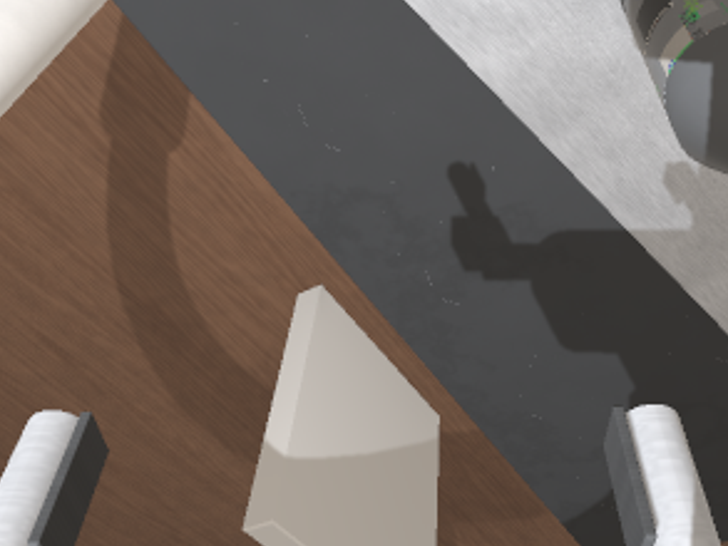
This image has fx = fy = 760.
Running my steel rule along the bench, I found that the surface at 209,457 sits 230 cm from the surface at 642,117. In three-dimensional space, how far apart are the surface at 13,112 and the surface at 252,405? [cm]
around 109.8 cm
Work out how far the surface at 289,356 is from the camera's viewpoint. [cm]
around 186.6 cm
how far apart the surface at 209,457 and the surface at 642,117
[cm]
230 cm
